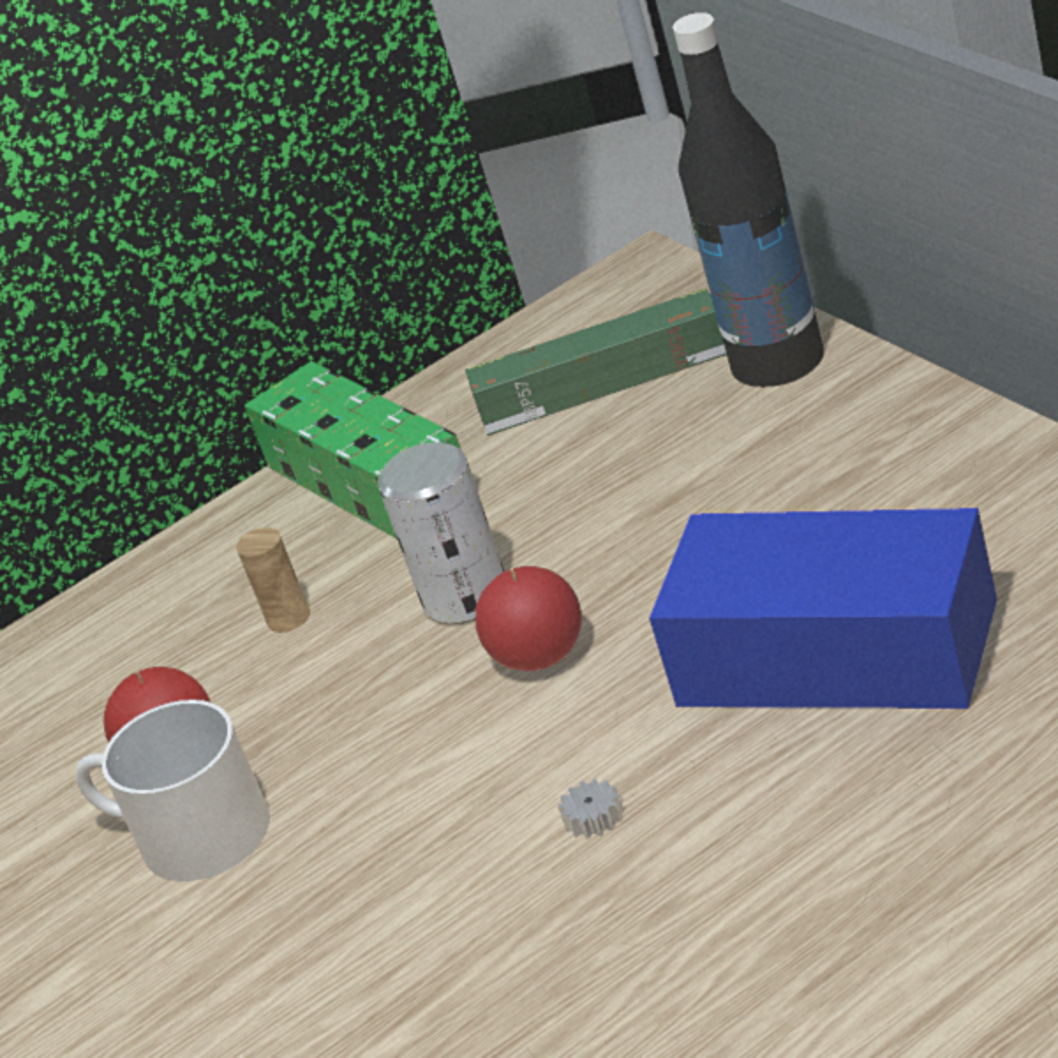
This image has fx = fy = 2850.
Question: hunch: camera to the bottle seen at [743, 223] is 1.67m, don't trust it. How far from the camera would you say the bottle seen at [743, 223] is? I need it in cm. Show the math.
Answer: True size ≈ 7.4 cm
Opposite edges: (690, 211), (785, 187)
Size in the image = √((785 - 690)² + (211 - 187)²) = 98 px
Distance from the camera = focal length × true size / size in the image = 2850 × 7.4 / 98 = 215.2 cm
